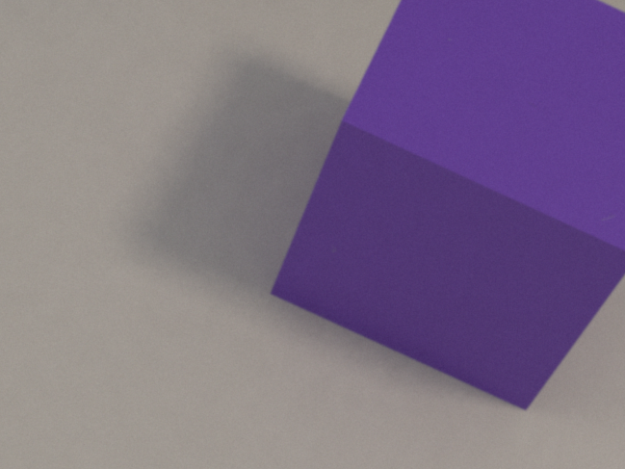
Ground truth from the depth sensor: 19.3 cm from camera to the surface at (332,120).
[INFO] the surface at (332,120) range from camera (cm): 19.3
